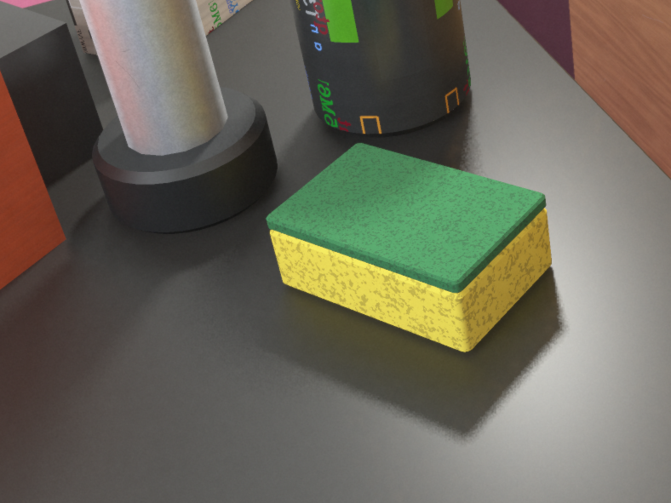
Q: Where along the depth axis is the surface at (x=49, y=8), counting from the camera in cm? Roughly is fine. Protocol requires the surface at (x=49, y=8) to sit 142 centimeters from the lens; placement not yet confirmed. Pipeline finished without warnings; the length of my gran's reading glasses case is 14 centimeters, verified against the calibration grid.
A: 81 centimeters
